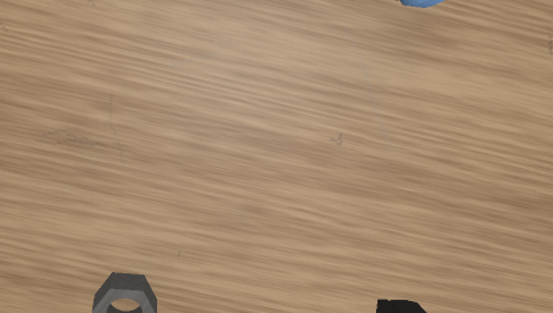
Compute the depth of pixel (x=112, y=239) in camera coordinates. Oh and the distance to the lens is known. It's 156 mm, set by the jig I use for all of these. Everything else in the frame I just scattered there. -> 156 mm
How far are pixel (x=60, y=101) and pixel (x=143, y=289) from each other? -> 57 mm
